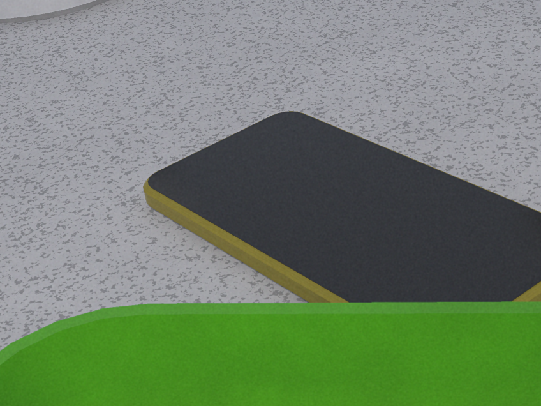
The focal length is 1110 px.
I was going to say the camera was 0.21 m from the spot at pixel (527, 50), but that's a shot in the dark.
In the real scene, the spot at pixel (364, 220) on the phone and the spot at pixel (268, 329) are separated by 0.07 m, point to point.
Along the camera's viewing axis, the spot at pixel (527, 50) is 0.44 m out.
